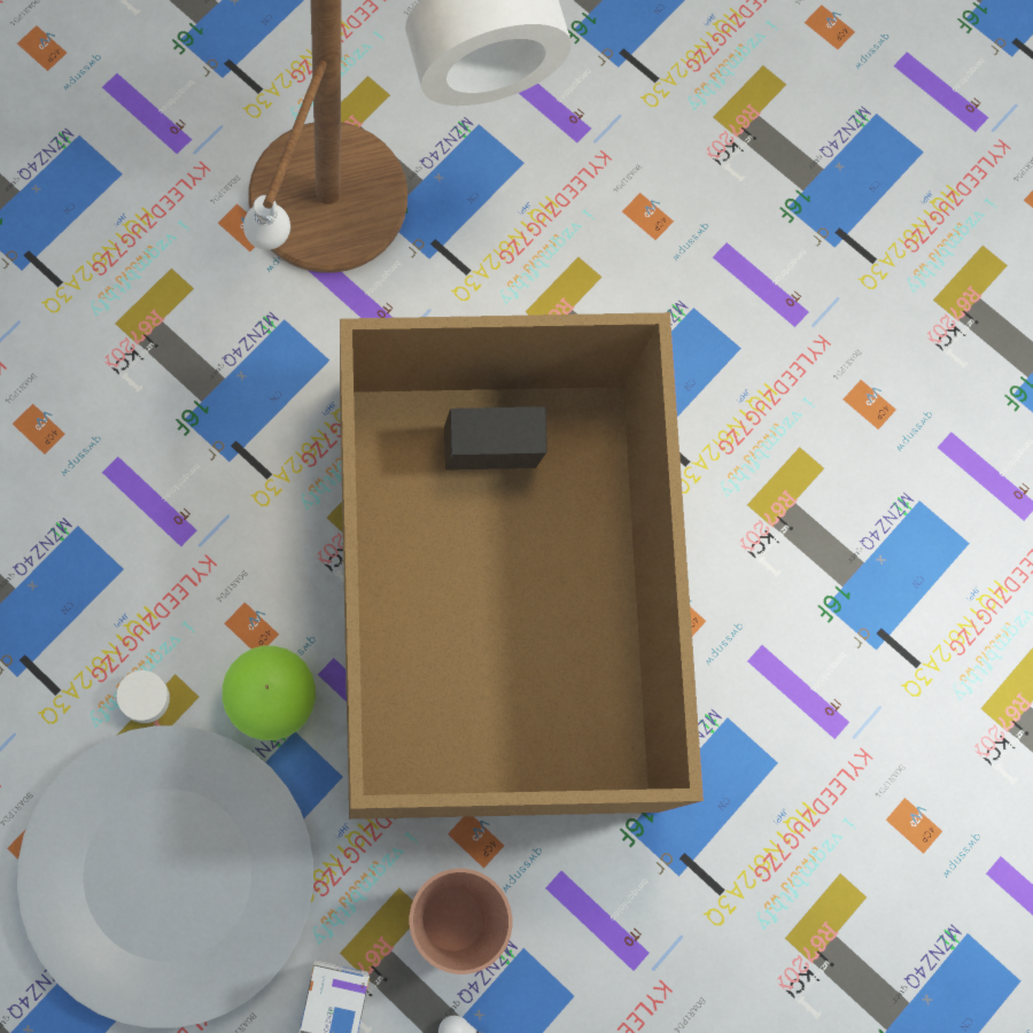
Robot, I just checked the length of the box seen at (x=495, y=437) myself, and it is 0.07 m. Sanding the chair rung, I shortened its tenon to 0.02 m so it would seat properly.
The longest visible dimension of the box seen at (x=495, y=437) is 0.07 m.
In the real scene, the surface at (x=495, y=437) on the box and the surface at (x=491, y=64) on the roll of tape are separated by 0.25 m, point to point.
